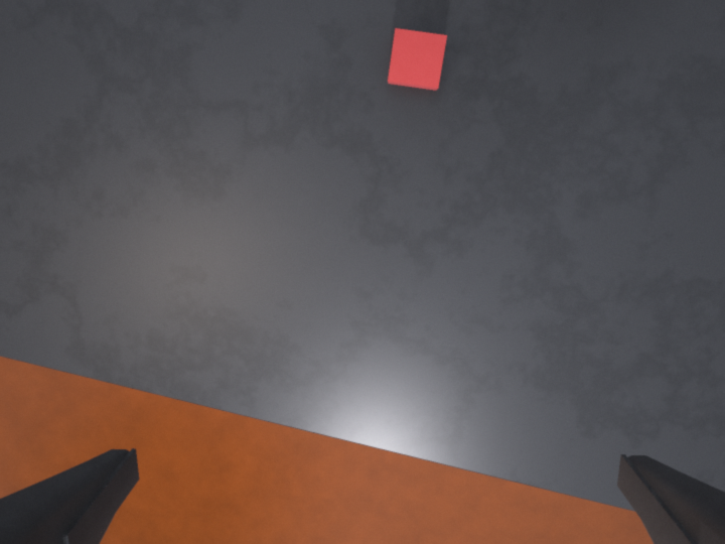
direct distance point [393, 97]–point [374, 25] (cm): 4.8
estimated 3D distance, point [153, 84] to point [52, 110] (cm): 8
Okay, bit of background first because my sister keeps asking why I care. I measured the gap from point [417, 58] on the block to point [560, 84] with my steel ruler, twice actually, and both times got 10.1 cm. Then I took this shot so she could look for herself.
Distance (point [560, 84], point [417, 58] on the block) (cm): 10.1
